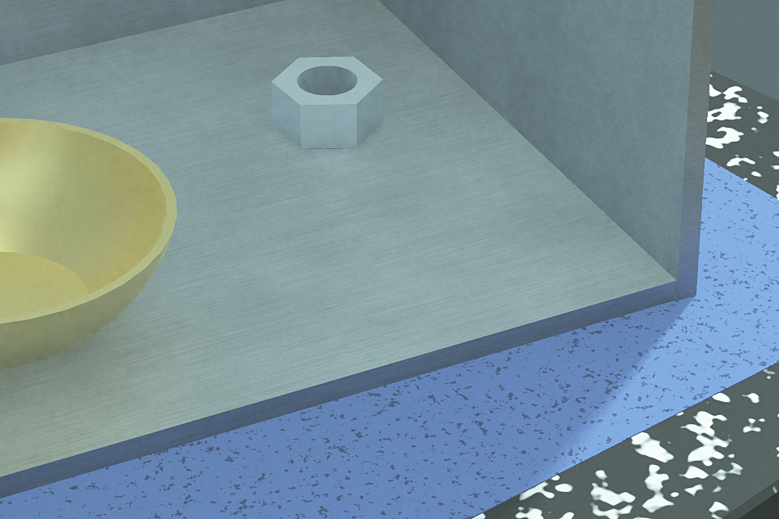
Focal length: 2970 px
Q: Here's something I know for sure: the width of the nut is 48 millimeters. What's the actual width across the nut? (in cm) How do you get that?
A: Actual size ~ 4.8 cm (as stated)
Answer: 4.8 cm
